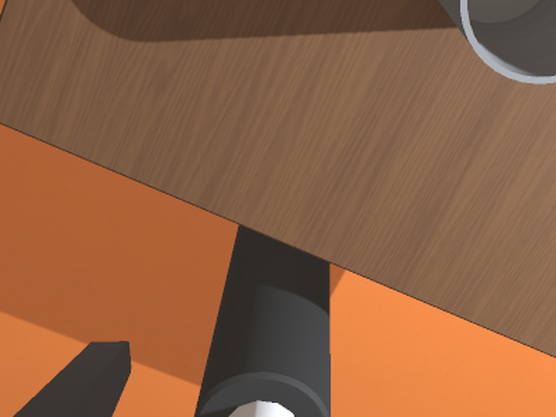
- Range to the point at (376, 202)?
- 19 in
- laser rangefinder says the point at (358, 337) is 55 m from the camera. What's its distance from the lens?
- I think there's been a mix-up: it looks like 54.6 in, not 55 m.
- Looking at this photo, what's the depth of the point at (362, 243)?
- 19.4 in
